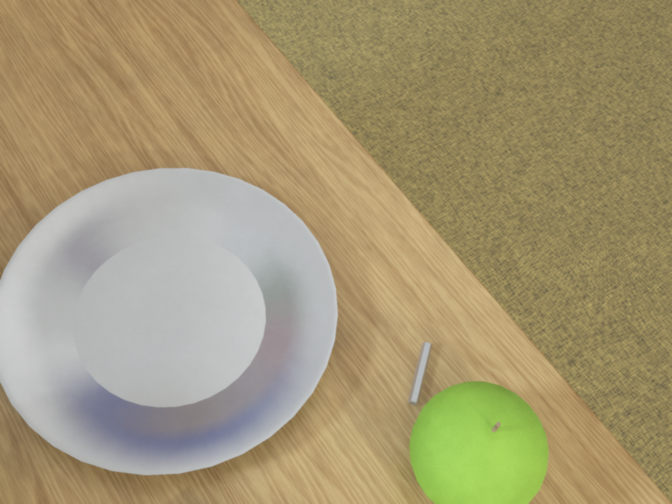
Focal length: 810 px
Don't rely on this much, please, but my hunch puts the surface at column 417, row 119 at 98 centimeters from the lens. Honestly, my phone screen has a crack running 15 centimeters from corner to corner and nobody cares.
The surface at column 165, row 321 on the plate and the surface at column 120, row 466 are 10 centimeters apart.
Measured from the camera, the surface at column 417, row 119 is 146 centimeters away.
